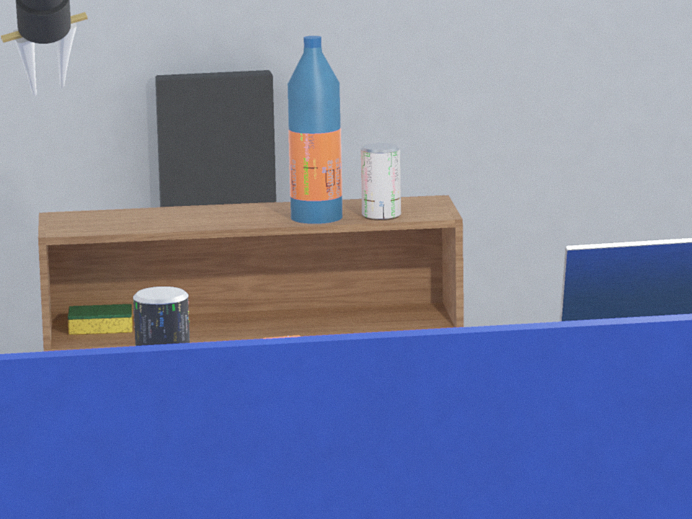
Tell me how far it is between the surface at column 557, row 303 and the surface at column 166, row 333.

around 3.58 m

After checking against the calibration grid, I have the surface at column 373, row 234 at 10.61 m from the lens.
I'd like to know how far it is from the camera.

10.61 m

